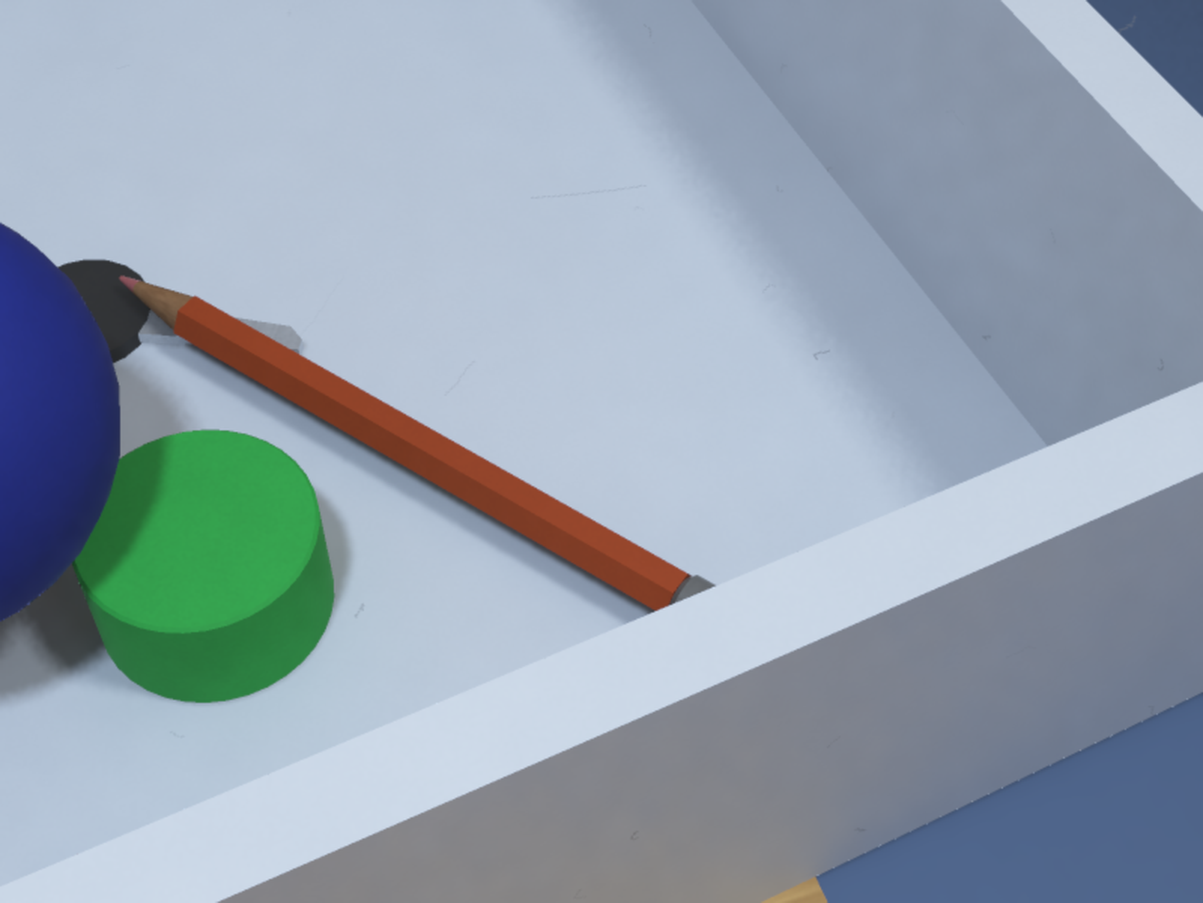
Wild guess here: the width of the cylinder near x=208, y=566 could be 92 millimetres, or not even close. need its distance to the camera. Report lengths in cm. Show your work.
Real span ≈ 3.8 cm
Endpoints: (91, 611), (321, 519)
Span in pixels = √((321 − 91)² + (611 − 519)²) = 248 px
Focal length ≈ 1850 px
Distance from the camera = focal length × real span / span in pixels = 1850 × 3.8 / 248 = 28.3 cm
